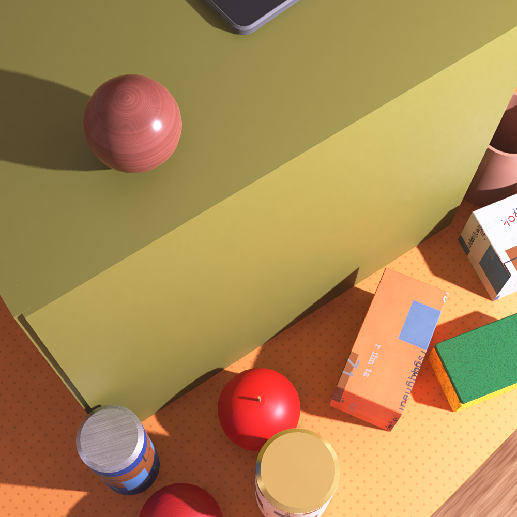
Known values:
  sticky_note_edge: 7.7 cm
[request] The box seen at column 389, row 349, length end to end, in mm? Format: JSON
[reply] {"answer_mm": 137}
